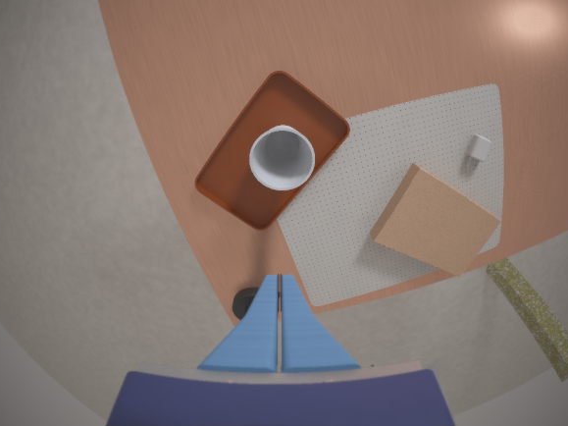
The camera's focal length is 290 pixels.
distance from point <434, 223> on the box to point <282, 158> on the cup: 26.7 centimetres
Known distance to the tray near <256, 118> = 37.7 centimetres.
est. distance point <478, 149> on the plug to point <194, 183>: 44.6 centimetres
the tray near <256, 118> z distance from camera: 37.7 centimetres
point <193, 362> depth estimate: 214.3 centimetres
